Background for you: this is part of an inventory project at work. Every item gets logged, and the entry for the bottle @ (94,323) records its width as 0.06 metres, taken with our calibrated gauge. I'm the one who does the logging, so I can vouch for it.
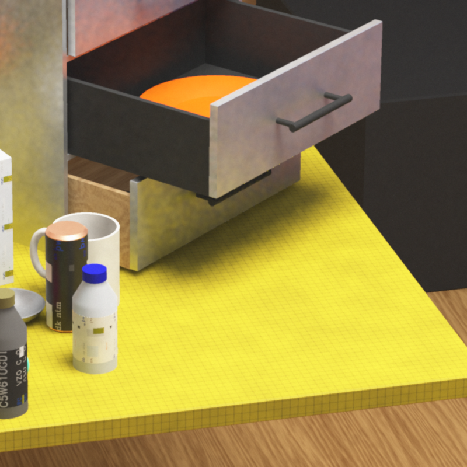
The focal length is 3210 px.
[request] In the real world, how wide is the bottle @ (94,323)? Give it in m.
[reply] 0.06
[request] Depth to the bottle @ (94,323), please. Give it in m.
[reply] 4.33
